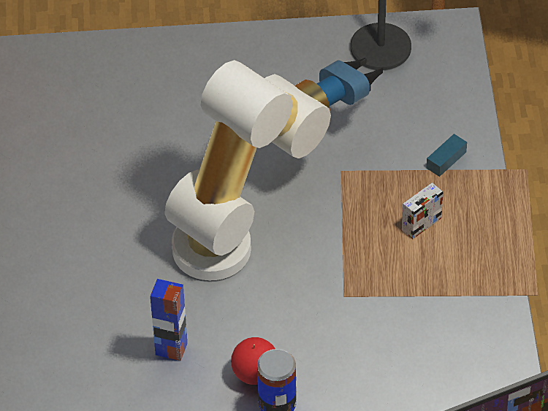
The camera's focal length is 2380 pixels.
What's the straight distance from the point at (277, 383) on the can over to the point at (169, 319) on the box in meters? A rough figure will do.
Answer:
0.2
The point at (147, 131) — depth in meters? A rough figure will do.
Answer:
4.6
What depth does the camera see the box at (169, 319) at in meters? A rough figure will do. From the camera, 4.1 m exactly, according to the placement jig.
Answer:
4.1
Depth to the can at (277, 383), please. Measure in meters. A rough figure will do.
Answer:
4
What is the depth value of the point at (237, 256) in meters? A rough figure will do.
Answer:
4.3
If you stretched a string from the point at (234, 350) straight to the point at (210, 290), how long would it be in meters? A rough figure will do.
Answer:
0.2
